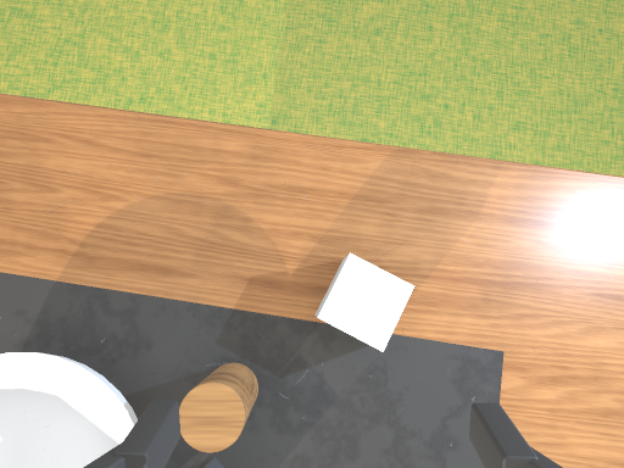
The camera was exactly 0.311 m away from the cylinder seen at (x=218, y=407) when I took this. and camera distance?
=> 0.311 m
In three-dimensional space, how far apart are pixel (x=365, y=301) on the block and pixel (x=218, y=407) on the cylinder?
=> 0.14 m
